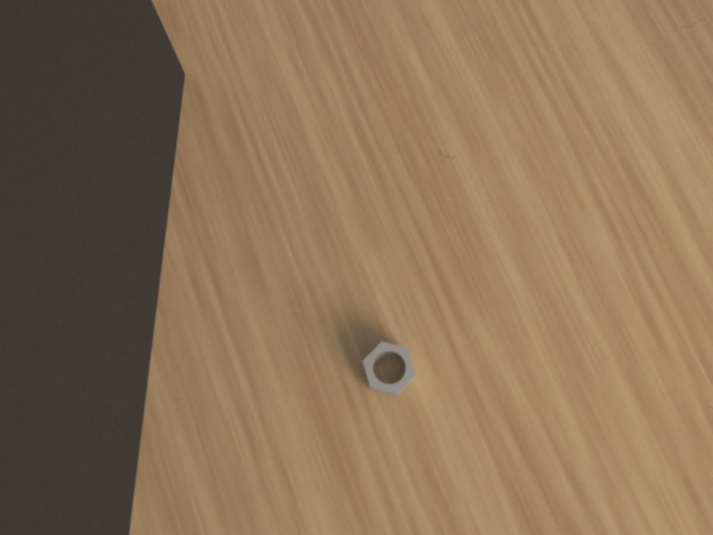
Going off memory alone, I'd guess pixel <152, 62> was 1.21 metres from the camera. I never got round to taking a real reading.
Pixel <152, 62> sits 0.2 metres from the camera.
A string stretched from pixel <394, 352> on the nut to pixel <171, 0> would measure 0.14 metres.
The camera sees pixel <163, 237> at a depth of 0.21 metres.
